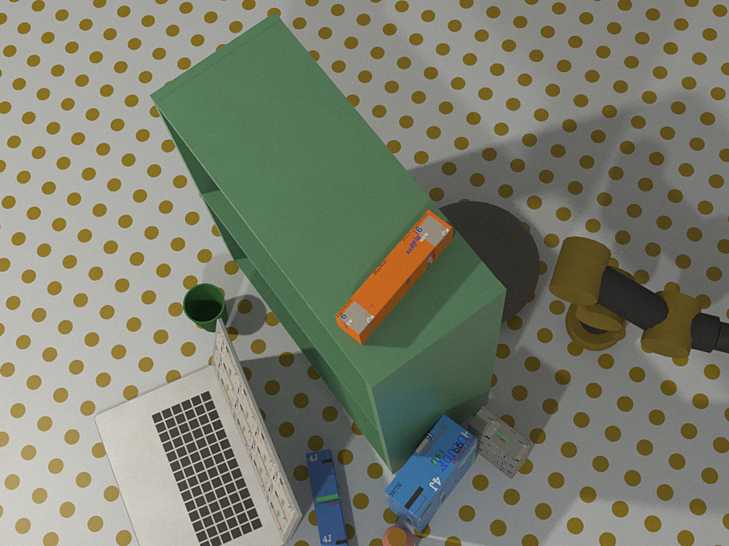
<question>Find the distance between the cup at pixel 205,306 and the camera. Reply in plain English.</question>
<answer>The depth at the cup at pixel 205,306 is 2.11m.</answer>
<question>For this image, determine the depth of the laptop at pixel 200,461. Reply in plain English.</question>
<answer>The camera sees the laptop at pixel 200,461 at a depth of 2.01m.</answer>
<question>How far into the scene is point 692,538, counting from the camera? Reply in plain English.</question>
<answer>The distance between the lens and point 692,538 is 1.93m.</answer>
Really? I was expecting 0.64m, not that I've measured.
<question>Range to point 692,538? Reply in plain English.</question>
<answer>The distance between the lens and point 692,538 is 1.93m.</answer>
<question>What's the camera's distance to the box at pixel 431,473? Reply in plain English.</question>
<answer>Relative to the camera, the box at pixel 431,473 sits at a depth of 1.78m.</answer>
